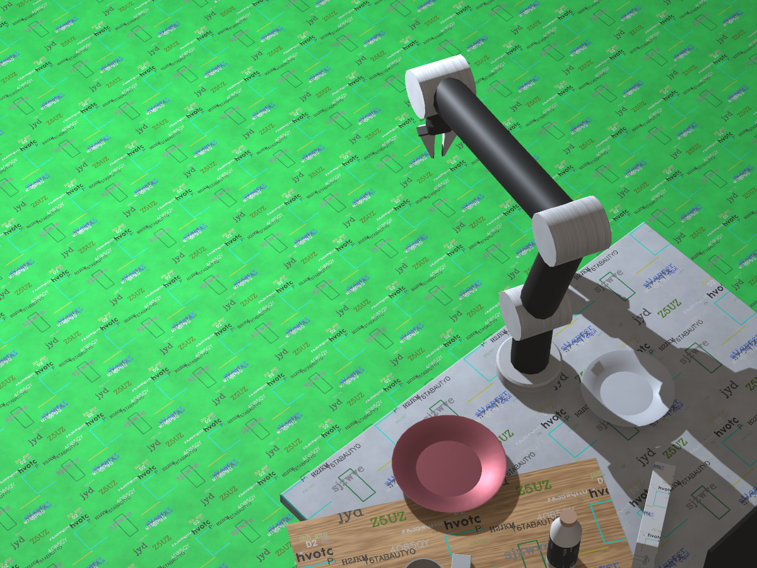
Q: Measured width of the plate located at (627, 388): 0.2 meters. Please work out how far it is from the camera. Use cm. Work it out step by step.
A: True span ≈ 20.0 cm (from the question)
Endpoints: (581, 388), (674, 388)
Span in the image = 674 - 581 = 93 px
Focal length ≈ 2190 px
Depth = focal length · true span / span in the image = 2190 · 20.0 / 93 = 471.0 cm
